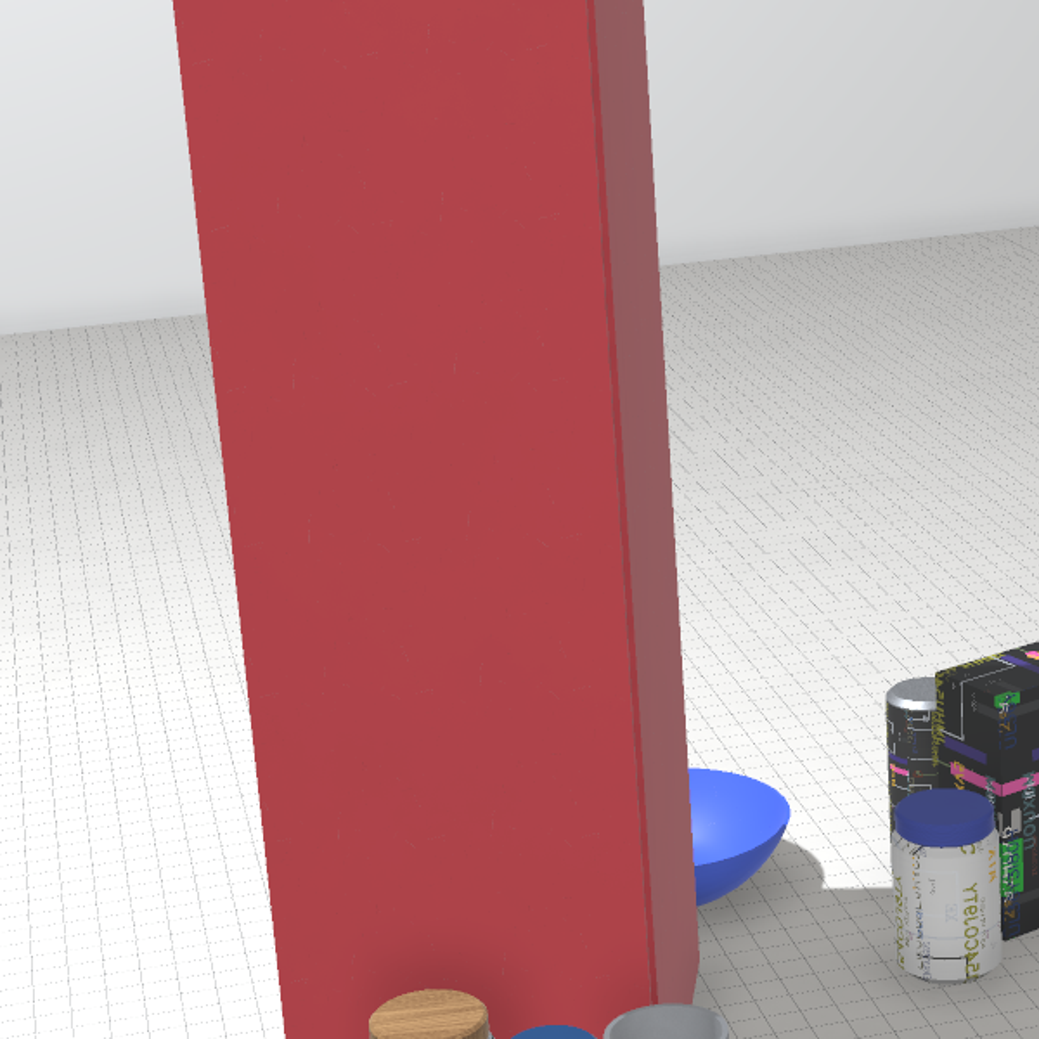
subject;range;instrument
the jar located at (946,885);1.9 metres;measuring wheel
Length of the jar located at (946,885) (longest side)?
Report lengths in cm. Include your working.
Depth = 190.0 cm (your figure)
Edges: (944, 788), (948, 984)
Size in pixels = sqrt((948 - 944)^2 + (984 - 788)^2) = 196 px
Focal length ≈ 2750 px
Real size = depth * size in pixels / focal length = 190.0 * 196 / 2750 = 13.5 cm
